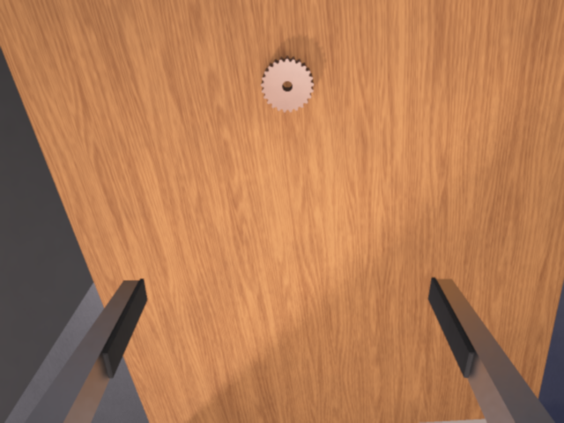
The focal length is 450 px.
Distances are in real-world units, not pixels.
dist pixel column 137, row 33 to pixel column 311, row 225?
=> 24.4 centimeters or so.
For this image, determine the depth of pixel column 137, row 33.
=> Roughly 38.8 centimeters from the viewpoint.
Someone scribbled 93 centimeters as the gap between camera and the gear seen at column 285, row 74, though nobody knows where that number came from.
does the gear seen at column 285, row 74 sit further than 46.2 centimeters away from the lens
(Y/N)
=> N
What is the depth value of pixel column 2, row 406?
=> Roughly 71.7 centimeters.
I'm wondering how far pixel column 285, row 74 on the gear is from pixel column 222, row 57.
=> My estimate is 5.8 centimeters.
